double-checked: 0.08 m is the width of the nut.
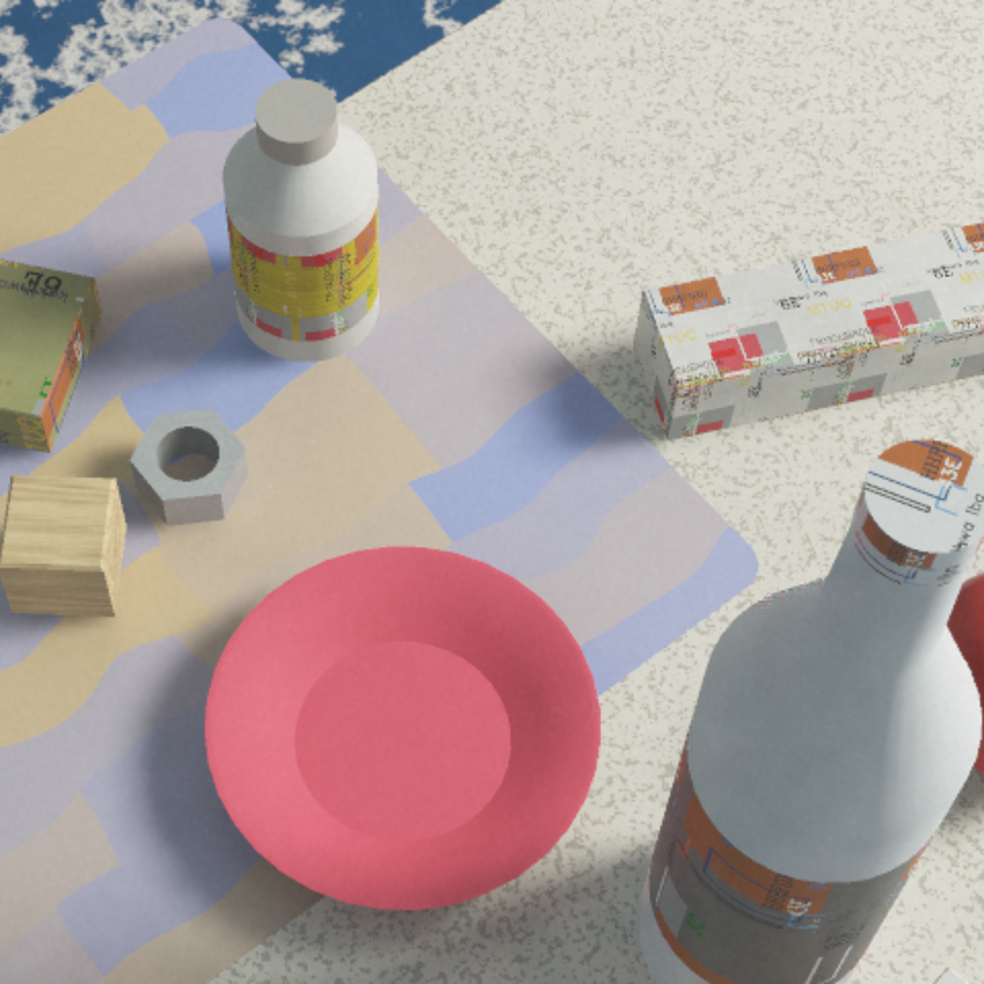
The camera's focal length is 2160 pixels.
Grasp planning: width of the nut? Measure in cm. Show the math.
Real size = 8.0 cm (as stated)
Answer: 8.0 cm
